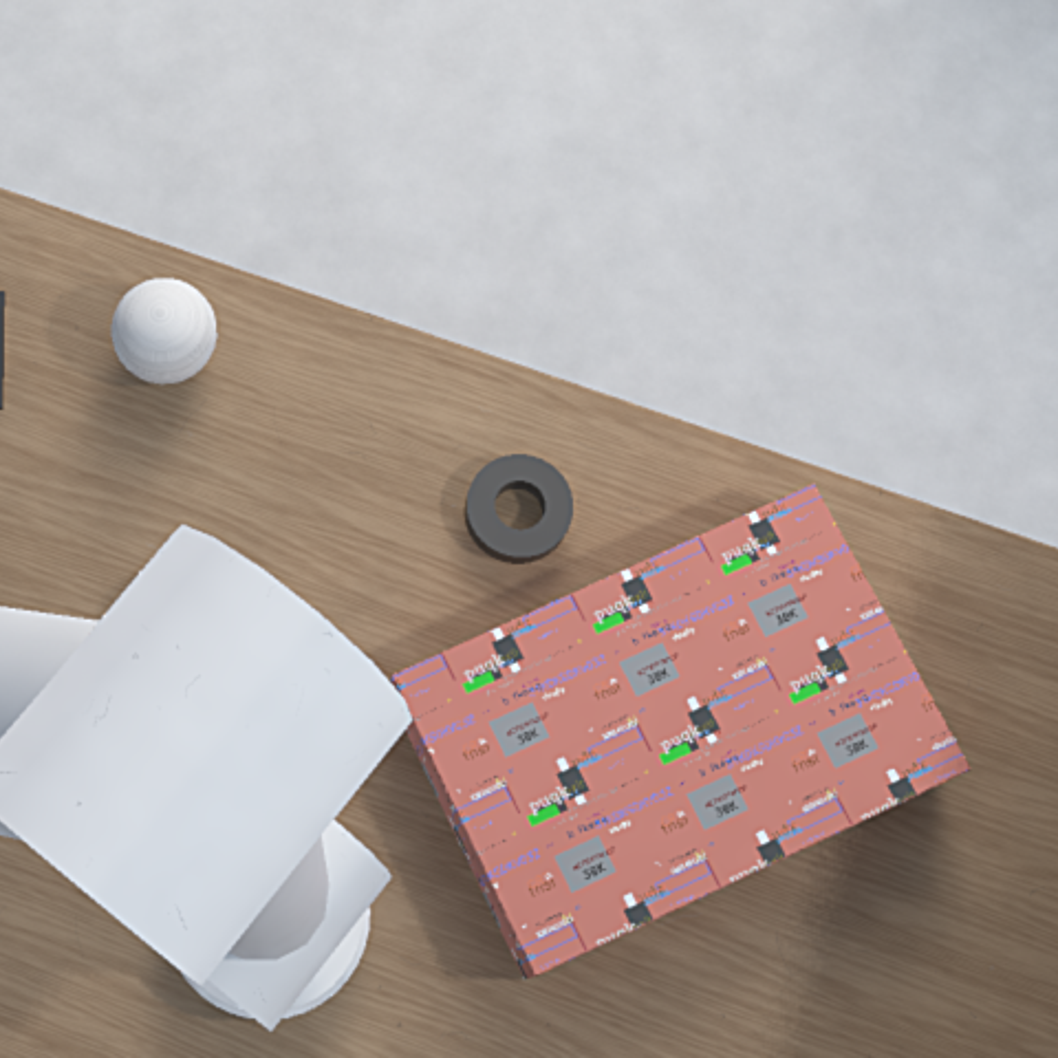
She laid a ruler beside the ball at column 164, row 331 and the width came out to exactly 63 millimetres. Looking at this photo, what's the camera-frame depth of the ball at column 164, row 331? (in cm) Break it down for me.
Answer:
Physical size ≈ 6.3 cm (from the question)
Edges: (113, 330), (214, 330)
Size in the image = 214 − 113 = 101 px
Focal length ≈ 1930 px
Depth = focal length × physical size ÷ size in the image = 1930 × 6.3 ÷ 101 = 120.4 cm
